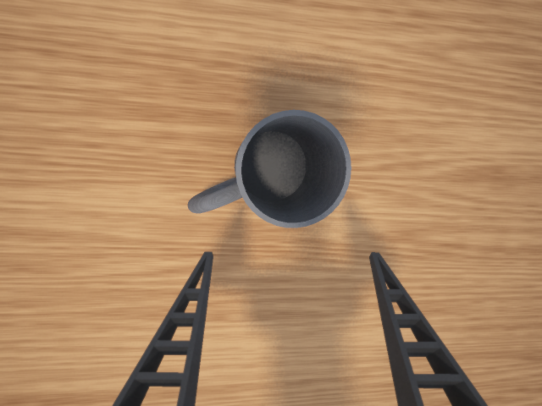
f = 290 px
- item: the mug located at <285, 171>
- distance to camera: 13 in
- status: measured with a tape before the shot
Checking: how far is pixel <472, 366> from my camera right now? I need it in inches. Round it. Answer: About 16 in
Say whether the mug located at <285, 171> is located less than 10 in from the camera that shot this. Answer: No
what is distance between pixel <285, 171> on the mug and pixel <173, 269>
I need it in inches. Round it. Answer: About 7 in
